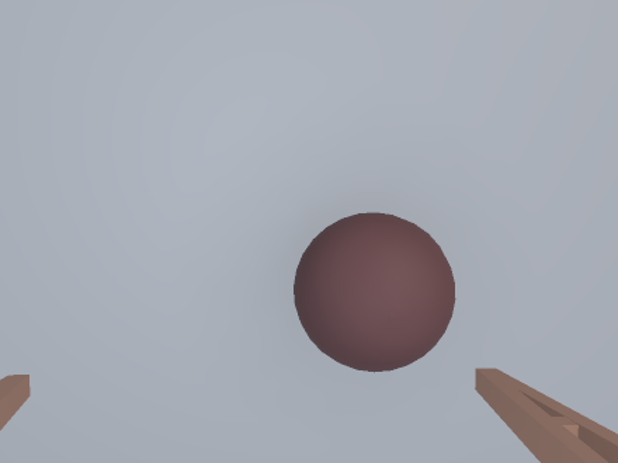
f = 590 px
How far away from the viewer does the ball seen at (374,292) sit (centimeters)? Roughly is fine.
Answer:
Approximately 14cm.
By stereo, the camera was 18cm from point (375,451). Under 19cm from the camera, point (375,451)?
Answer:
Yes.
